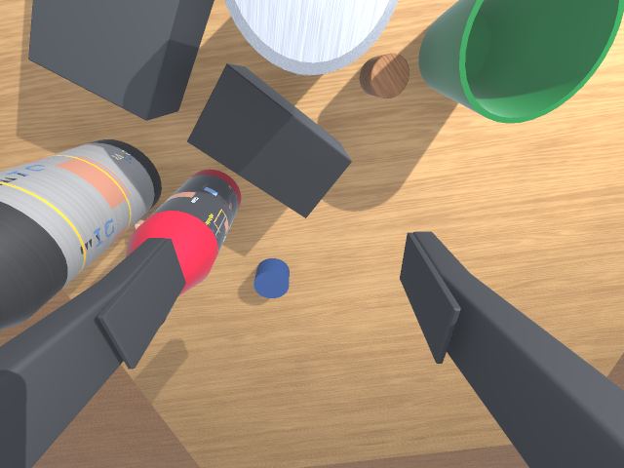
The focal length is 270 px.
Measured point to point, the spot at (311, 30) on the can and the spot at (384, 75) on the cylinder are 10 cm apart.
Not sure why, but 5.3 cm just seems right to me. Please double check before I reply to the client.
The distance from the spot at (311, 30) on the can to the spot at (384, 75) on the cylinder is 10 cm.
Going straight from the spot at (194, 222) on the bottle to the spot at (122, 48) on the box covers 10.5 cm.
